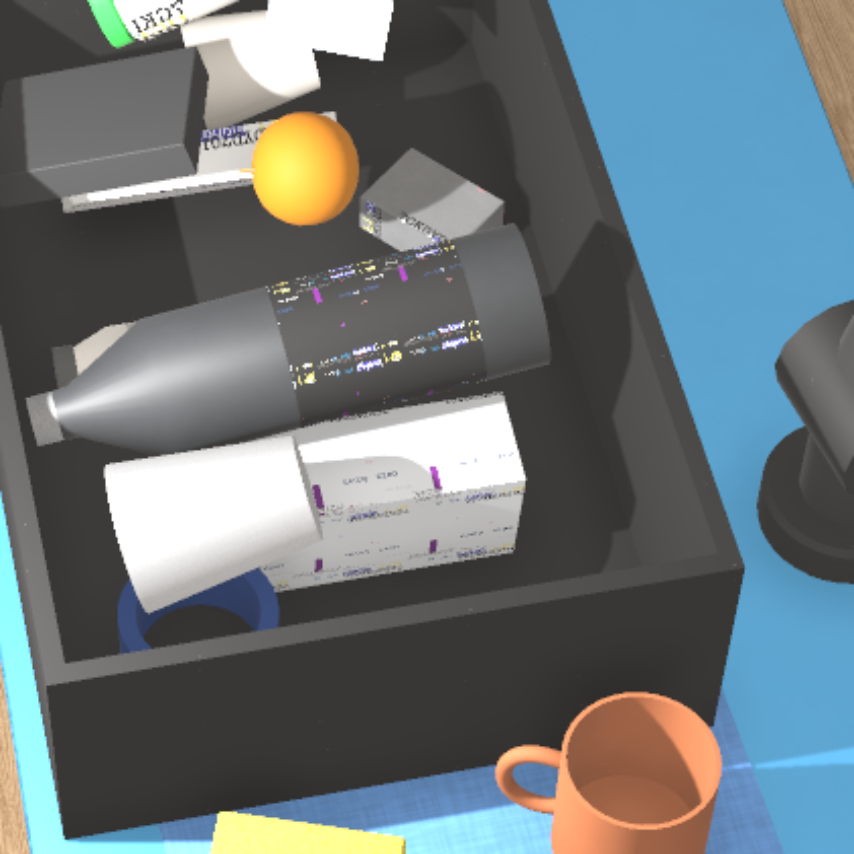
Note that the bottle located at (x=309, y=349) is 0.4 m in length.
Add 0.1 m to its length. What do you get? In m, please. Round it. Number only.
0.5
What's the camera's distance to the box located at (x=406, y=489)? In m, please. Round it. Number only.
2.5
